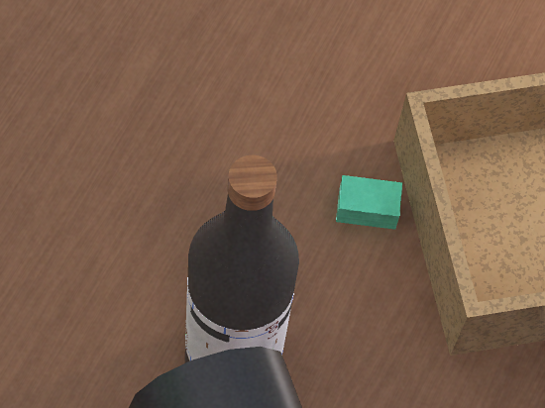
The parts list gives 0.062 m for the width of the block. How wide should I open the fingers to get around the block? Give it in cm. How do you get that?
Real size ≈ 6.2 cm (your figure)
No estimate is needed, so the answer is 6.2 cm.
